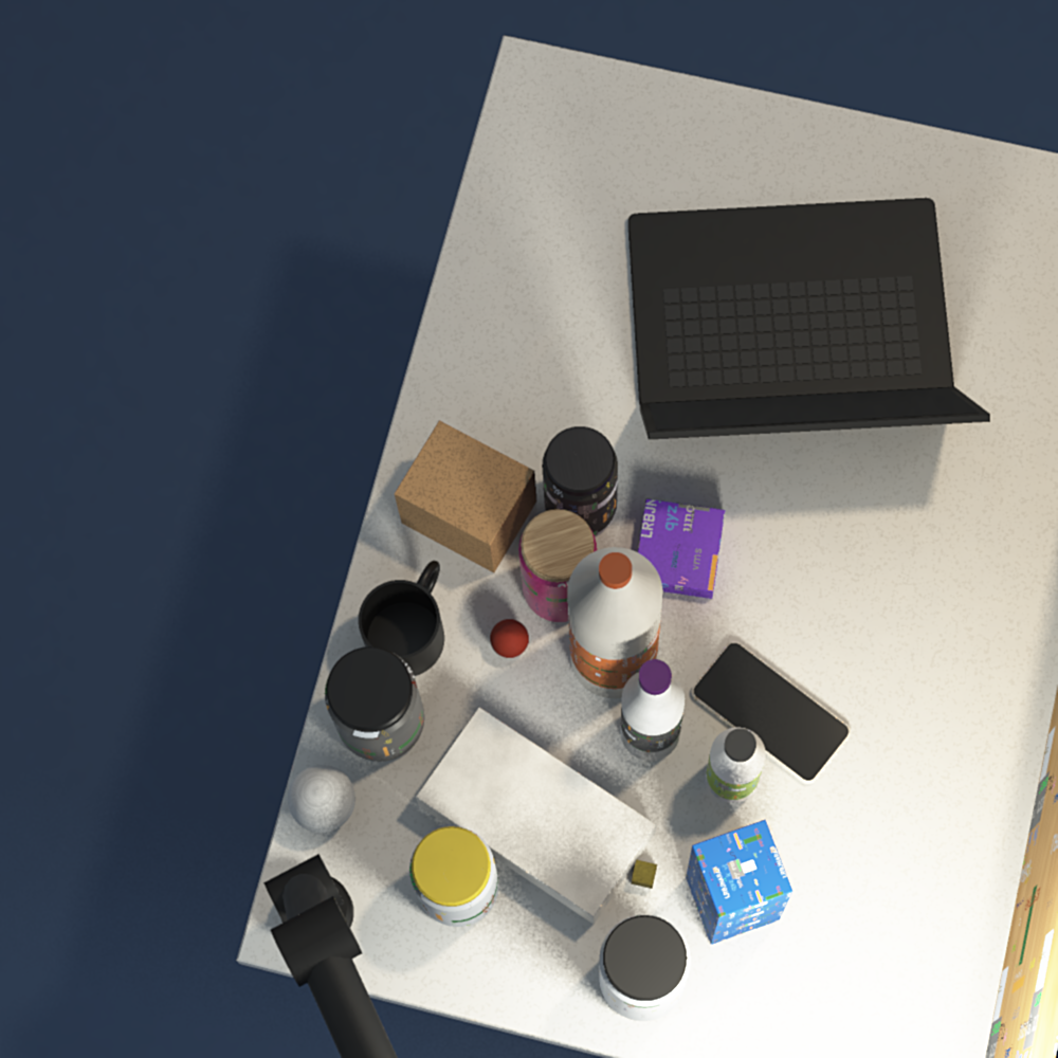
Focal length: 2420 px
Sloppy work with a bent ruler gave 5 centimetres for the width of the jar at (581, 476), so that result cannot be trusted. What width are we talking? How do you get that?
Distance from the camera: about 237.6 cm
Edges: (543, 480), (617, 480)
Apparent span = 617 - 543 = 74 px
Actual span = distance from the camera * apparent span / focal length = 237.6 * 74 / 2420 = 7.3 cm
